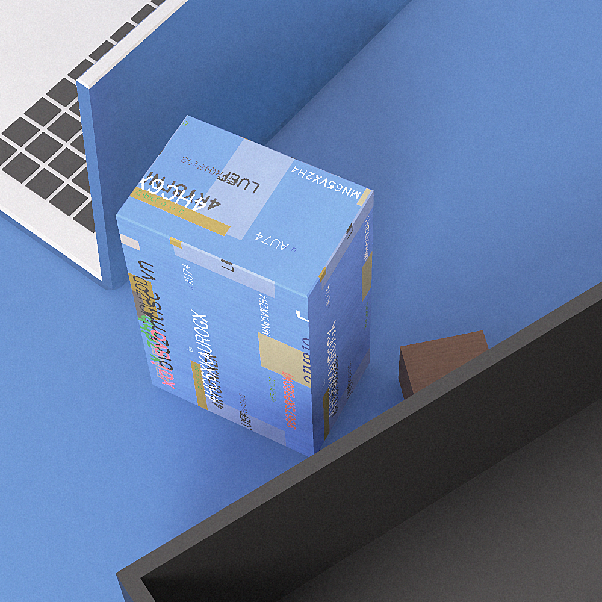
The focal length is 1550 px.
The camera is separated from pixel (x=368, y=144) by 92.1 cm.
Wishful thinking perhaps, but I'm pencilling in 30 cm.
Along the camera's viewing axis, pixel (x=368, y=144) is 92.1 cm out.
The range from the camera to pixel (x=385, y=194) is 90.2 cm.
